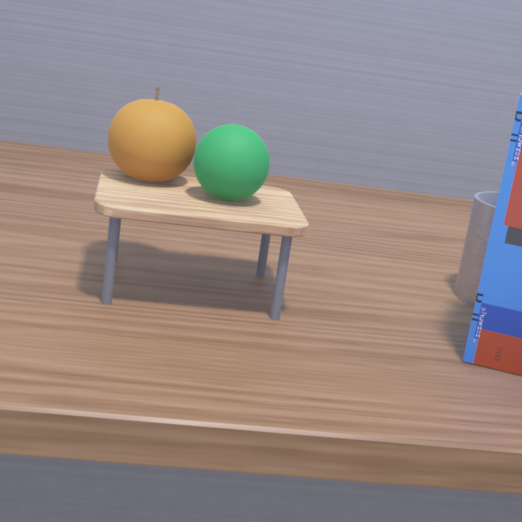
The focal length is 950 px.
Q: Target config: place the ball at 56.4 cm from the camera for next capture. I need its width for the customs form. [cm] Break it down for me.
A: Distance from the camera ≈ 69.2 cm
Opposite edges: (193, 162), (269, 162)
Span in the image = 269 - 193 = 76 px
True span = distance from the camera * span in the image / focal length = 69.2 * 76 / 950 = 5.5 cm
